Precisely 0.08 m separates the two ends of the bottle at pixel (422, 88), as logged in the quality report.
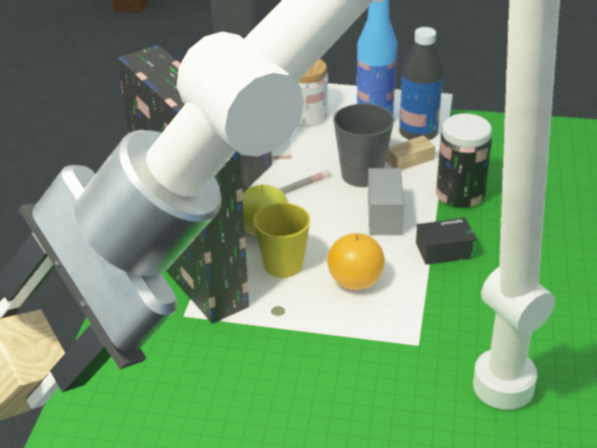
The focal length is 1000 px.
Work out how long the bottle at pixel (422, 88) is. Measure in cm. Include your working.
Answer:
Physical size ≈ 8.0 cm (your figure)
Answer: 8.0 cm
